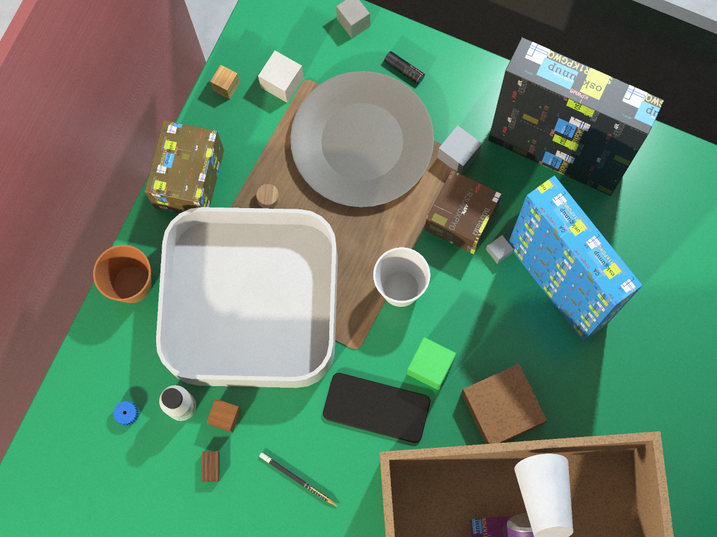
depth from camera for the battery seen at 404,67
Estimated at 6.8 ft.
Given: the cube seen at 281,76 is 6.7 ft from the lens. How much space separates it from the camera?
It's 6.7 ft away.
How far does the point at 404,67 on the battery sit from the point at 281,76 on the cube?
Straight line: 0.7 ft.
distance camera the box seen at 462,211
The camera is 6.4 ft from the box seen at 462,211.
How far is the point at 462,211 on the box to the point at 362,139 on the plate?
It comes to 0.7 ft.
